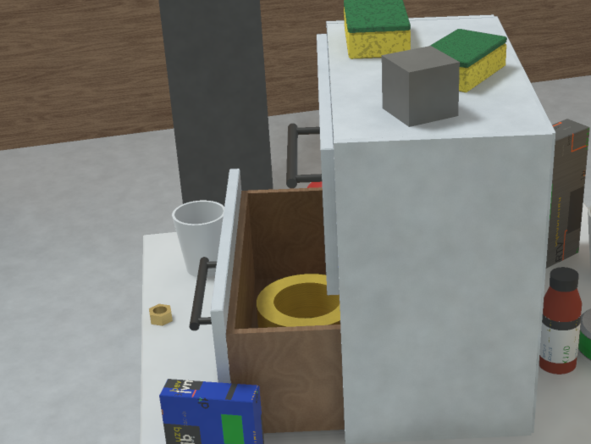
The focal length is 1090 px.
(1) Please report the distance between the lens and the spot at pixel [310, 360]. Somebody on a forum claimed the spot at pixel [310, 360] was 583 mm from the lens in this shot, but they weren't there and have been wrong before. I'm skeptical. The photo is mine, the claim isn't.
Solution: roughly 1059 mm
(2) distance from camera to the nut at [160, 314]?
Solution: roughly 1301 mm
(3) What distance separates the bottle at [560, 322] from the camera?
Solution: roughly 1142 mm
